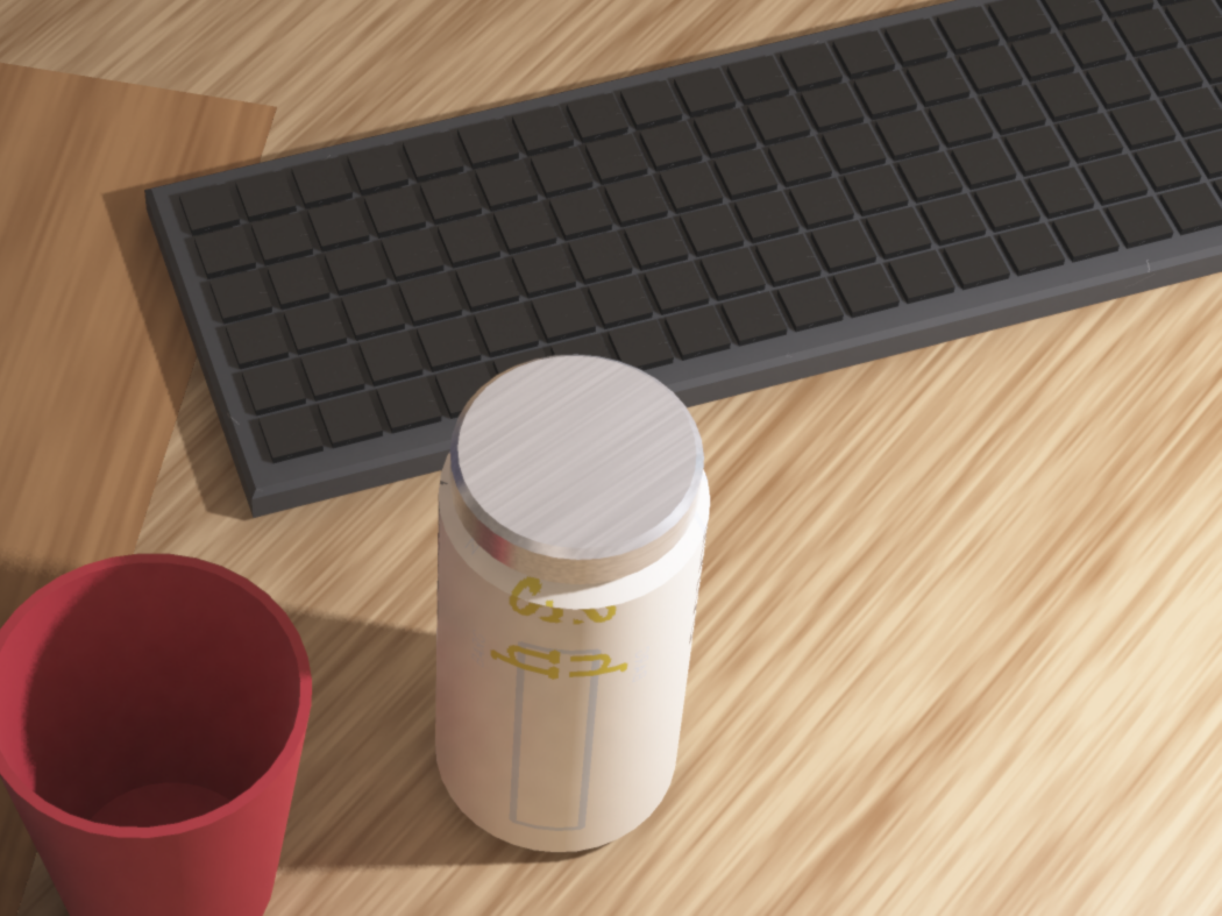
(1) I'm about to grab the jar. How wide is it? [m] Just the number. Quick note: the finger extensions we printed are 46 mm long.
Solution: 0.067
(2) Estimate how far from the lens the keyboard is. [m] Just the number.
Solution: 1.016
